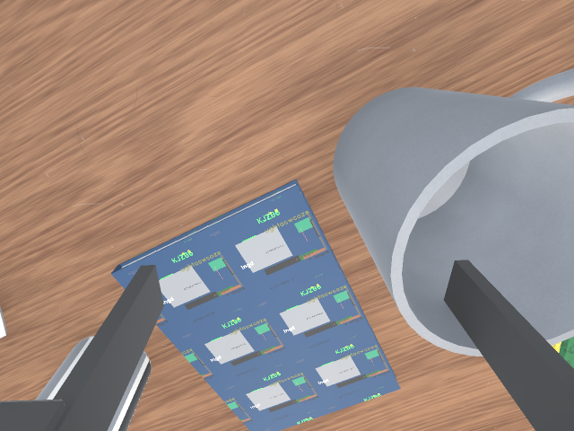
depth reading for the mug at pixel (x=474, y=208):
0.16 meters
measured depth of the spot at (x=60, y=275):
0.19 meters
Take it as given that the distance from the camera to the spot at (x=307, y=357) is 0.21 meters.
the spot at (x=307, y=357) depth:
0.21 meters
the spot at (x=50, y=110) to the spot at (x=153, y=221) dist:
0.07 meters
